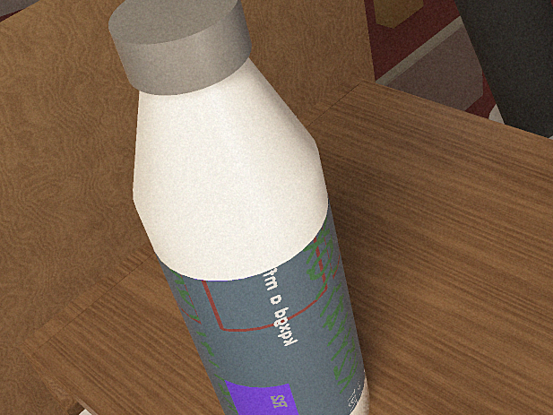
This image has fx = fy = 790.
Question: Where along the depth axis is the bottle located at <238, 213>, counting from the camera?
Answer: 18.5 centimeters

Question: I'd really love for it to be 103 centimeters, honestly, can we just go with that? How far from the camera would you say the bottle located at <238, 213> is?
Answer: 18.5 centimeters

